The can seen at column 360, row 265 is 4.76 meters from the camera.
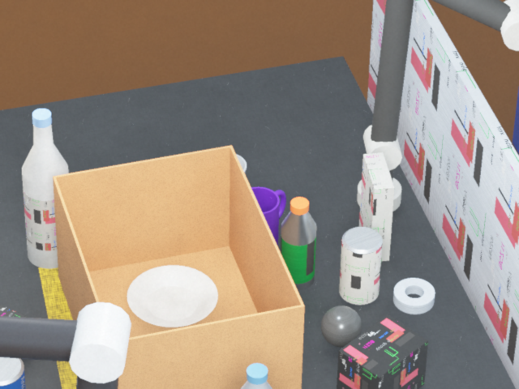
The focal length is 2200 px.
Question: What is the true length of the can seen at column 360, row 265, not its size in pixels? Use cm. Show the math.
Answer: Depth ≈ 476.0 cm, as given
Edge pixels: (357, 304), (363, 226)
Apparent size = √((363 - 357)² + (304 - 226)²) = 78 px
Real size = depth · apparent size / focal length = 476.0 · 78 / 2200 = 16.9 cm
